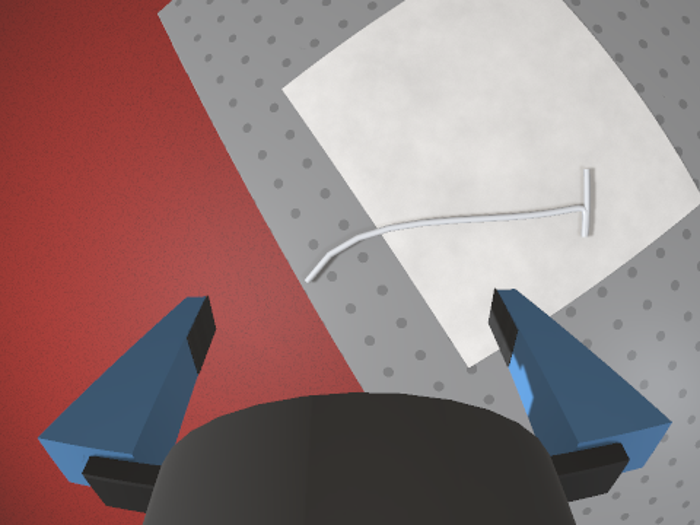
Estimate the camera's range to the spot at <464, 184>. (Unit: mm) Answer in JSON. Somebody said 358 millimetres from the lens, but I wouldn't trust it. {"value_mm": 410}
